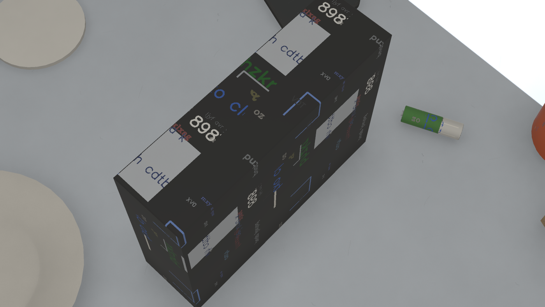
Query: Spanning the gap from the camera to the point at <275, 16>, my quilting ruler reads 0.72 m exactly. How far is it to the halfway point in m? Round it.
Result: 0.36
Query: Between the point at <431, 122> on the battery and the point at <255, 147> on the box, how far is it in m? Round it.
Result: 0.22
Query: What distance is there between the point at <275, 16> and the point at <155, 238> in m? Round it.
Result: 0.28
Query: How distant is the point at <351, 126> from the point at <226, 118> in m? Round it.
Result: 0.13
